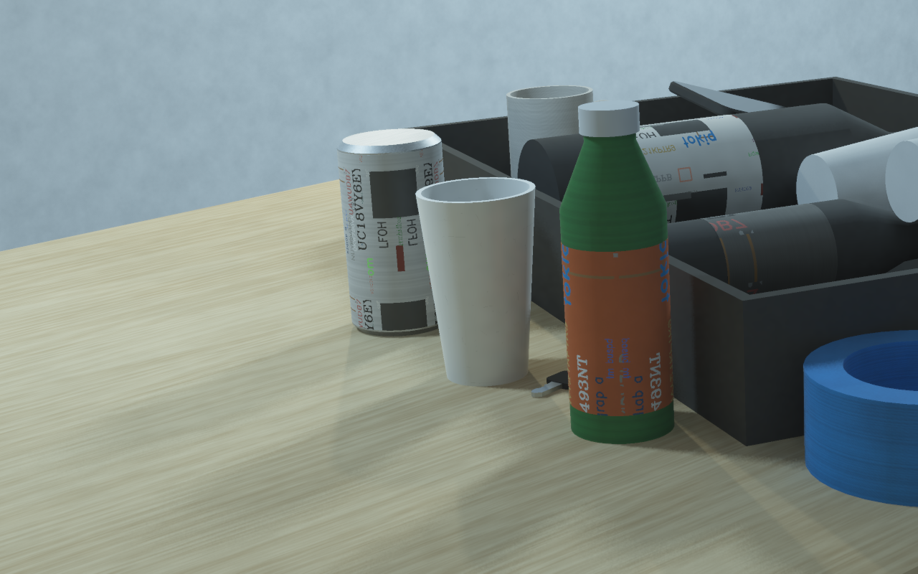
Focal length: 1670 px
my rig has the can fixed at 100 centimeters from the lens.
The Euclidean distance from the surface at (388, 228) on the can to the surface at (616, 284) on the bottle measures 24 centimeters.
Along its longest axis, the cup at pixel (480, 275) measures 12 centimeters.
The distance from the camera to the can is 100 centimeters.
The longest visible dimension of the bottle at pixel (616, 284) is 17 centimeters.
